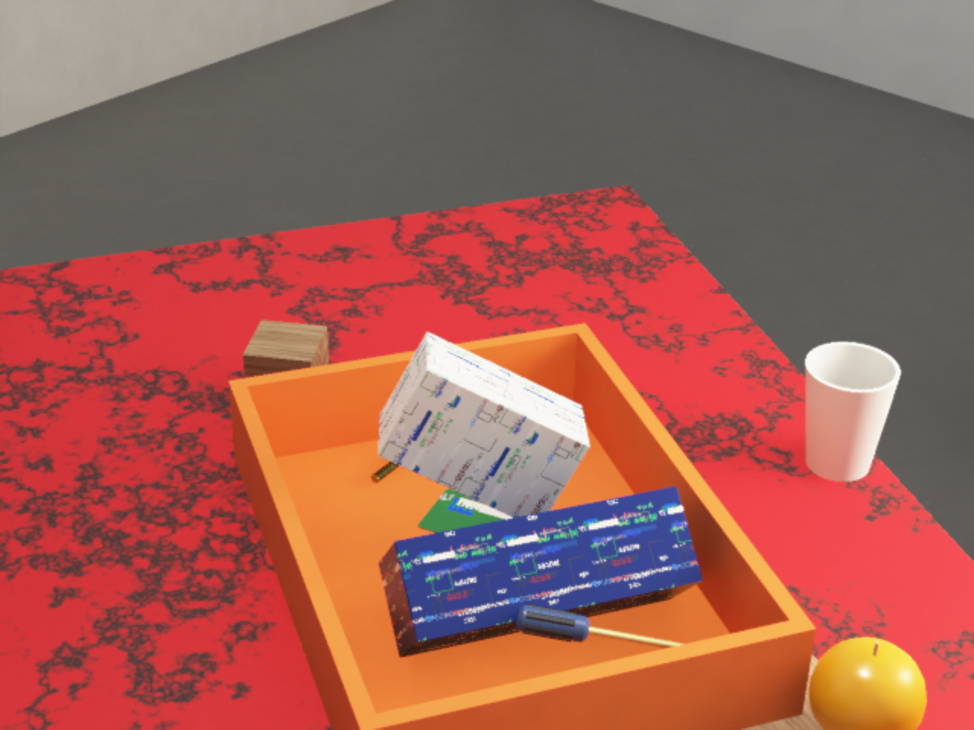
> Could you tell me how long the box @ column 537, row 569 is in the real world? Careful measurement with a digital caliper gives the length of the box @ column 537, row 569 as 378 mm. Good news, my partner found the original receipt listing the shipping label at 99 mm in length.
378 mm
